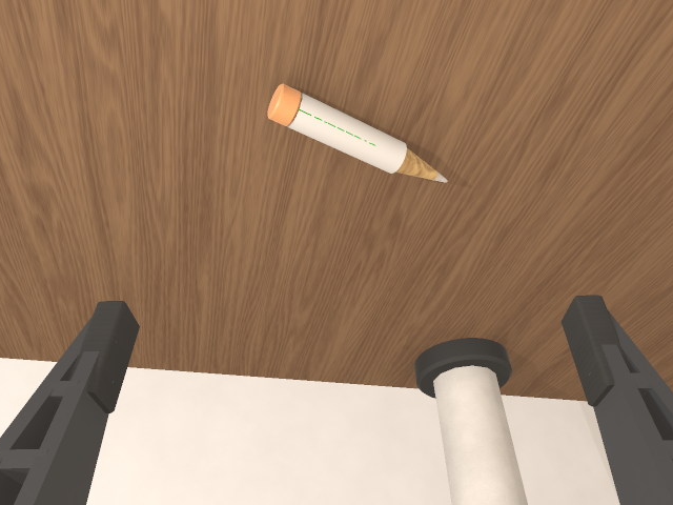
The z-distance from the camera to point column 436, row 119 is 28cm.
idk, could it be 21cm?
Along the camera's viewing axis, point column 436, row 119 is 28cm out.
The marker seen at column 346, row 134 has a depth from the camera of 27cm.
